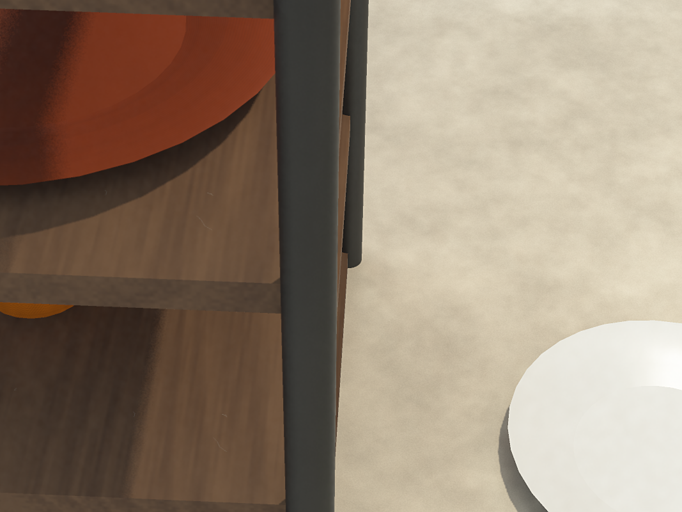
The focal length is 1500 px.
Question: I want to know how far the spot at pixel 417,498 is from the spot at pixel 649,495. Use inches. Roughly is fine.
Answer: 6

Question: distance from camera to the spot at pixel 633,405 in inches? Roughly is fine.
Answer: 43

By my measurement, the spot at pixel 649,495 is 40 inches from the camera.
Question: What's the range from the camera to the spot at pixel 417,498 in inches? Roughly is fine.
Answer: 40

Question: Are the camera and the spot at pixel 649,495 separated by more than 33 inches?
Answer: Yes.

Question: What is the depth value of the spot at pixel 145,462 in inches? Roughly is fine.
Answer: 27

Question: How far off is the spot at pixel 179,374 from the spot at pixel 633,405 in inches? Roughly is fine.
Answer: 18

